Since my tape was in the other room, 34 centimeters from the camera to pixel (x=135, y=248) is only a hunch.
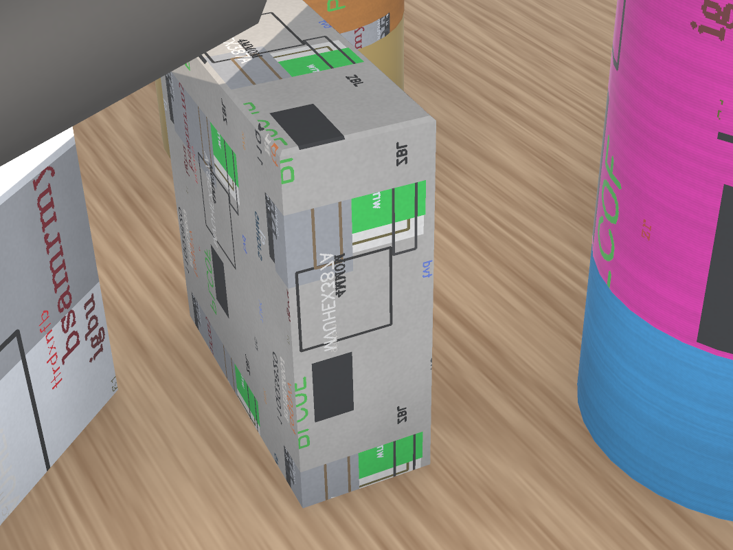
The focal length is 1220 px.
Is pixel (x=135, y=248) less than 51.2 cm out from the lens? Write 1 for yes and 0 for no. 1
